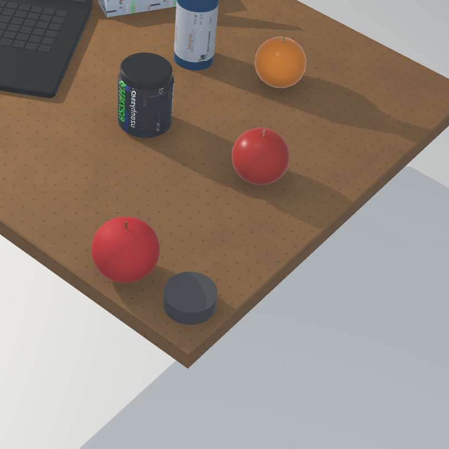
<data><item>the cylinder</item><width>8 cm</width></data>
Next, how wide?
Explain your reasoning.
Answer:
Real size = 8.0 cm (as stated)
No estimate is needed, so the answer is 8.0 cm.
